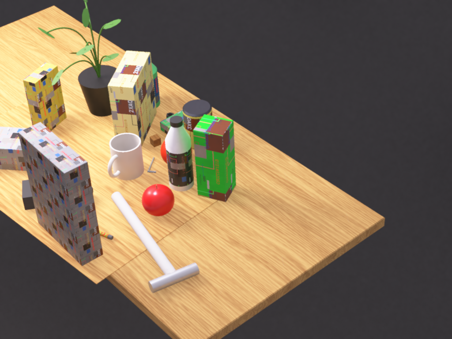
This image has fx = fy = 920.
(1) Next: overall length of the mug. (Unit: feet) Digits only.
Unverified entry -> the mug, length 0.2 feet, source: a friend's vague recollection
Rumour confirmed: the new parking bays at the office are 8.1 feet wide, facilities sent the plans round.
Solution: 0.4
